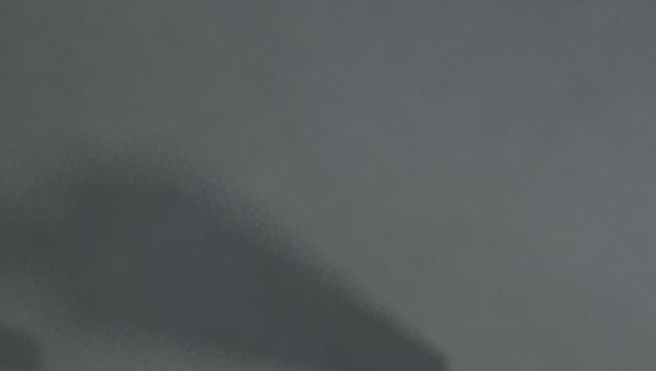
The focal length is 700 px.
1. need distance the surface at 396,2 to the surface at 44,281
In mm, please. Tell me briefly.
~95 millimeters
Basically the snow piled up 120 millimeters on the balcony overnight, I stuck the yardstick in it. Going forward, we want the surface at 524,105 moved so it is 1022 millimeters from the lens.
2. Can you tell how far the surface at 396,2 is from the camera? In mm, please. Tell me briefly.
Roughly 135 millimeters from the viewpoint.
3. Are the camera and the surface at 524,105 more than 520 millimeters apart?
no
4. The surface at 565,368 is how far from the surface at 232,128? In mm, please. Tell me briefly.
86 millimeters or so.
